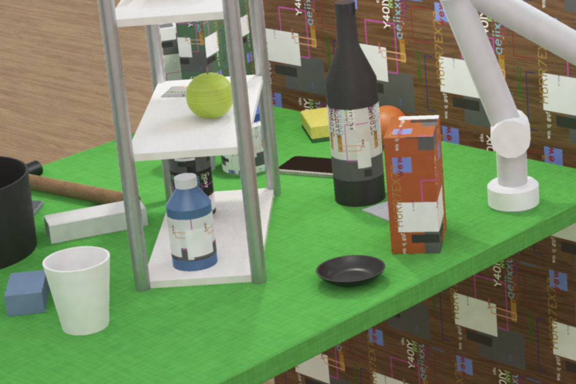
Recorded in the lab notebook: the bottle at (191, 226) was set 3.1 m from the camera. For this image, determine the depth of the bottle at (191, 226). Based on your figure, 3.1 m.
